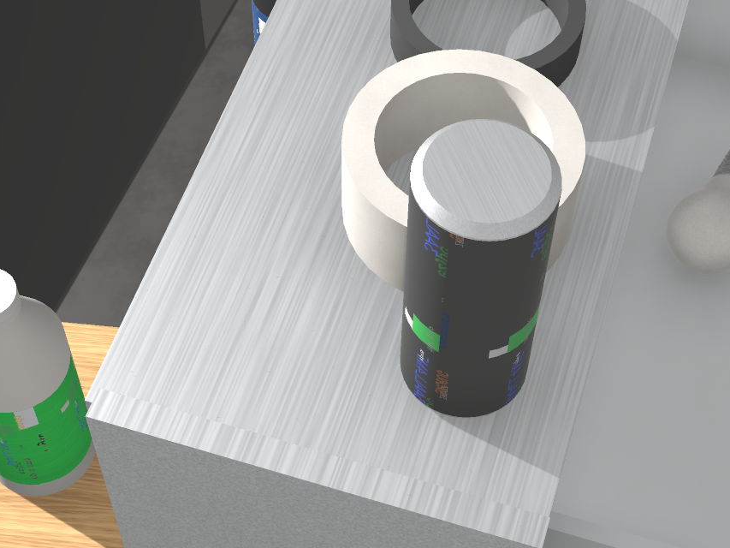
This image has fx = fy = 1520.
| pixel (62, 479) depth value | 0.89 m |
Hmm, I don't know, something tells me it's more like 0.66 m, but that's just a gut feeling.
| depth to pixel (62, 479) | 0.89 m |
